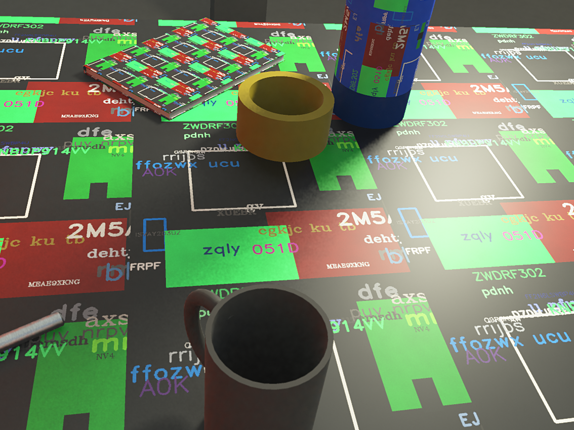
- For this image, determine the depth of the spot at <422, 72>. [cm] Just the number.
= 76.5
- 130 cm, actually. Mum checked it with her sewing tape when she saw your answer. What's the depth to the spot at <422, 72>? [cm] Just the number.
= 130
